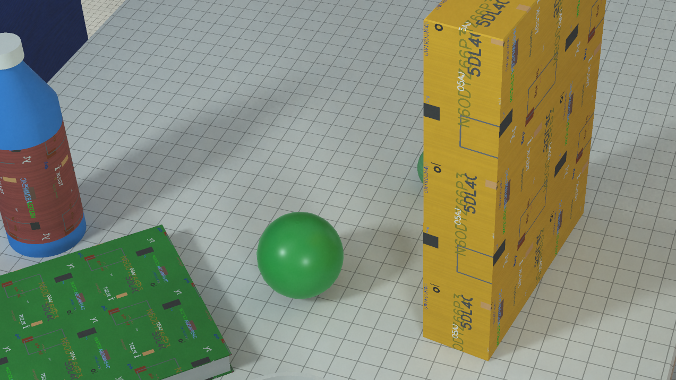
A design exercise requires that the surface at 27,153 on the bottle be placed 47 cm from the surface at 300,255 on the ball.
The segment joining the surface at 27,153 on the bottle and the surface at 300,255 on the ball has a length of 22.4 cm.
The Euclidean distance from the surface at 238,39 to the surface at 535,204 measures 46.4 cm.
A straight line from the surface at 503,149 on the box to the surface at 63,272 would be 37.8 cm long.
